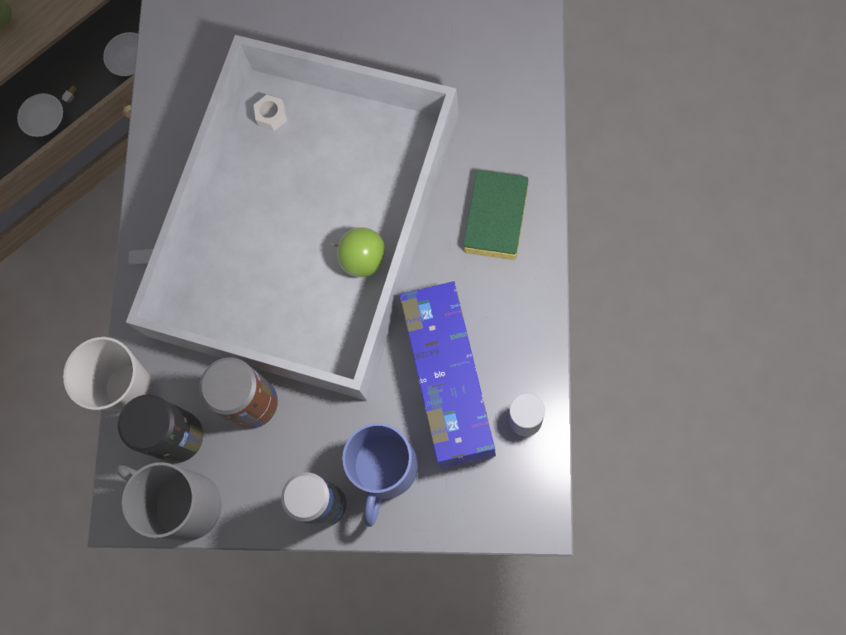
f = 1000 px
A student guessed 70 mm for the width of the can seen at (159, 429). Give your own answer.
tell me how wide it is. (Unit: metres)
0.062

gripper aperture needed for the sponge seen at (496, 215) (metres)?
0.068

